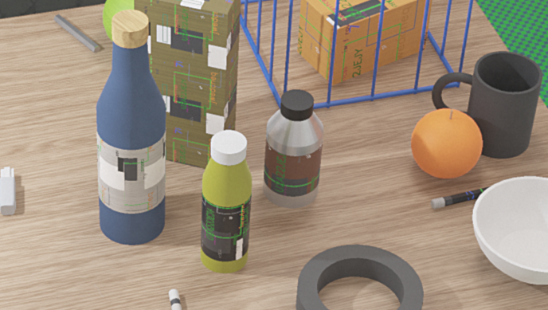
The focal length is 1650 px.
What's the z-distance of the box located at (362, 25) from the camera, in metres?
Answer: 1.64 meters or so.
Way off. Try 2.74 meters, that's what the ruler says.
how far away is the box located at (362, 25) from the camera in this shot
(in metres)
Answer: From what you told me, 2.74 meters.
